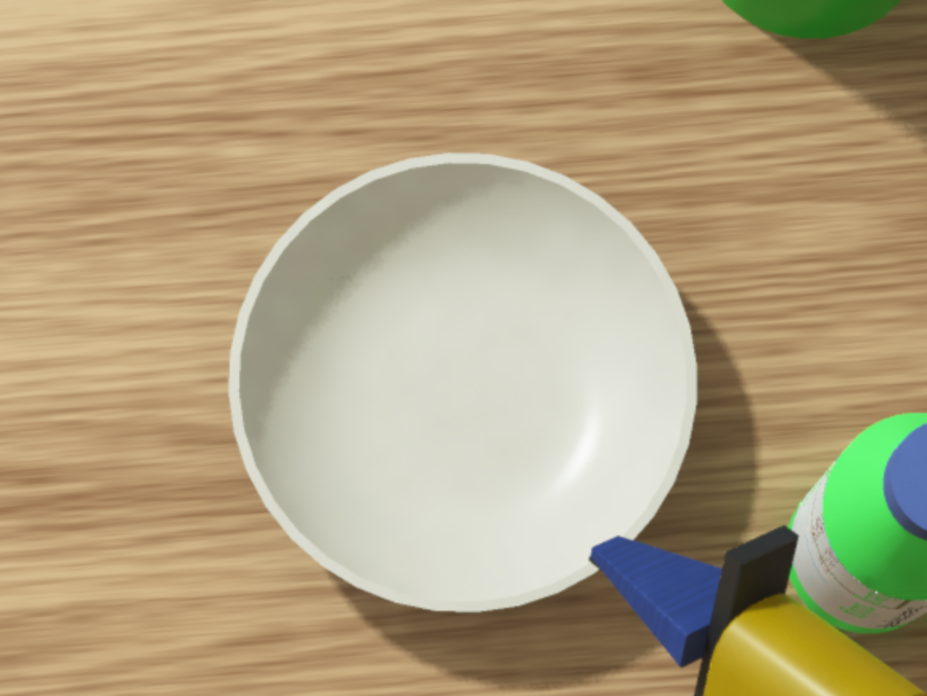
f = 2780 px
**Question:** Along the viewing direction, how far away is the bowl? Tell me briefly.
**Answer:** Depth: 844 mm.

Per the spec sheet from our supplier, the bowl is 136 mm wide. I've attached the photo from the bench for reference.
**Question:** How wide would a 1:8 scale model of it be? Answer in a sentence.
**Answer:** That would be 17 mm.

